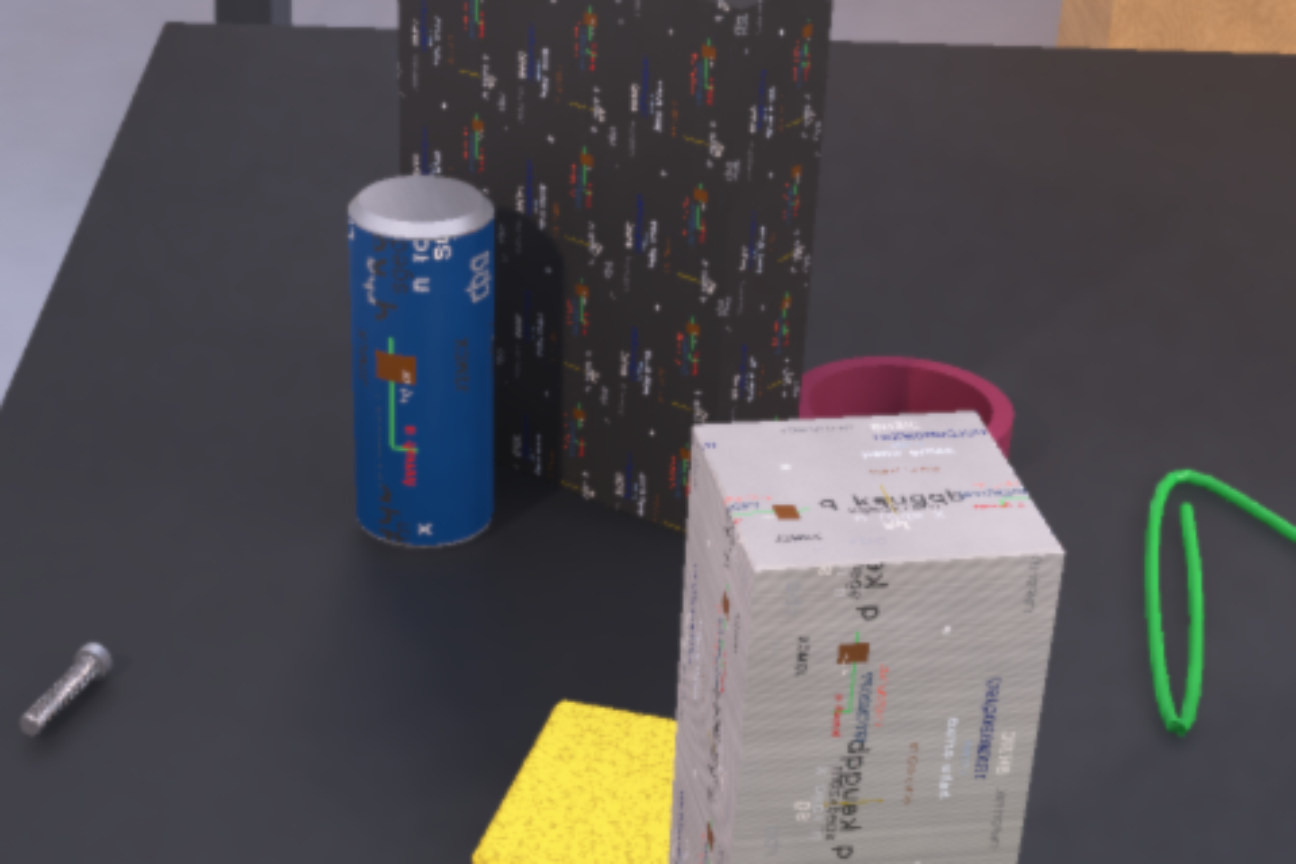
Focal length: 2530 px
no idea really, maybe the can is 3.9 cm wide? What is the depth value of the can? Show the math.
Actual span ≈ 5.2 cm
Edges: (352, 363), (492, 363)
Apparent span = 492 − 352 = 140 px
Distance from the camera = focal length × actual span / apparent span = 2530 × 5.2 / 140 = 94.0 cm
